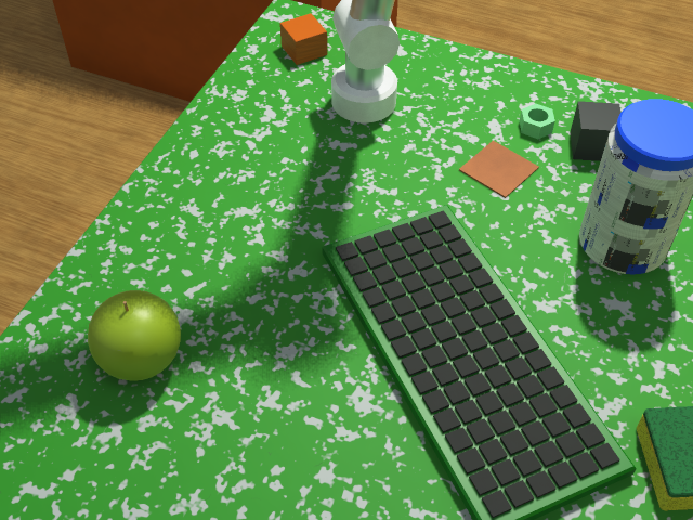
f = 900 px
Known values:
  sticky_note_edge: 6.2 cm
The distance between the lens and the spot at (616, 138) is 73.8 cm.
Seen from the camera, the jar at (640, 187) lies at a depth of 73.4 cm.
